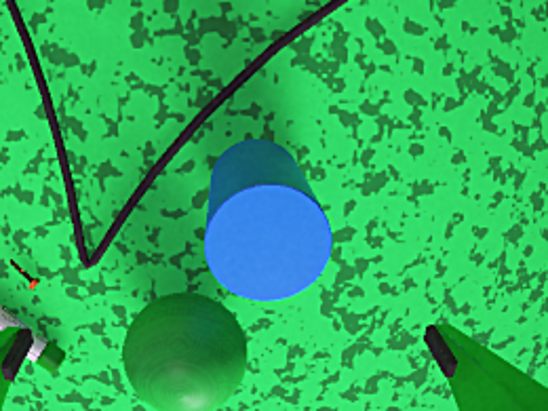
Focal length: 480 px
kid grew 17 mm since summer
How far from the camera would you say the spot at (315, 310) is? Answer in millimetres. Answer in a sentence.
The spot at (315, 310) sits 239 mm from the camera.

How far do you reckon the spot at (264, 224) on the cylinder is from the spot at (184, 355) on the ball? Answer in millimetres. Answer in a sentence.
The vector from the spot at (264, 224) on the cylinder to the spot at (184, 355) on the ball has a length of 70 mm.

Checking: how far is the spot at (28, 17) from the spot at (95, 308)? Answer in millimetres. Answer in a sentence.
From the spot at (28, 17) to the spot at (95, 308) it is 144 mm.

